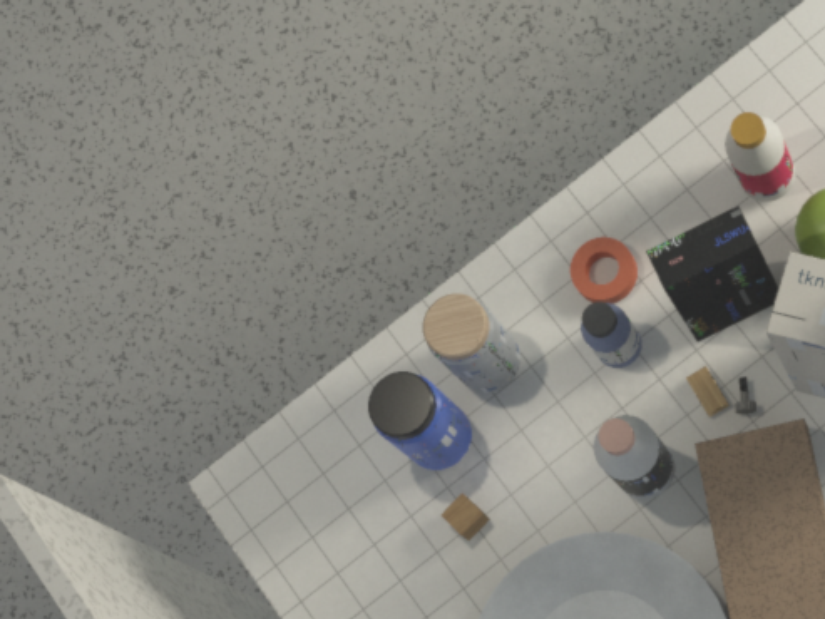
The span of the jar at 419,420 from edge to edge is 0.06 meters.
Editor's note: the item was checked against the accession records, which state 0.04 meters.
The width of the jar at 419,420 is 0.04 meters.
